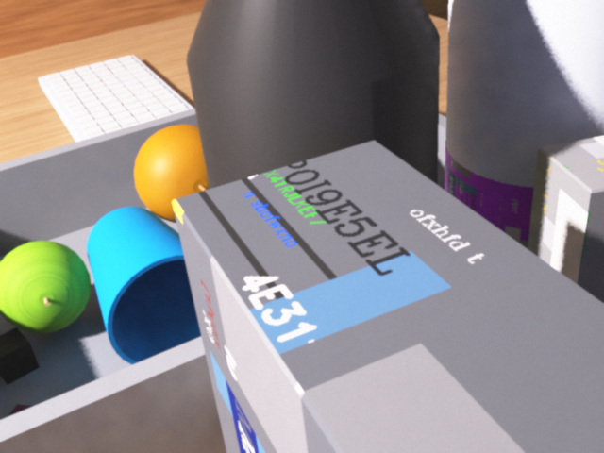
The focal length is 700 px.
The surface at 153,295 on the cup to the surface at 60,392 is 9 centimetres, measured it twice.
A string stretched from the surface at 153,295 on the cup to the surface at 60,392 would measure 9 centimetres.
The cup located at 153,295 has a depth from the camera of 49 centimetres.
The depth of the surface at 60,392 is 44 centimetres.
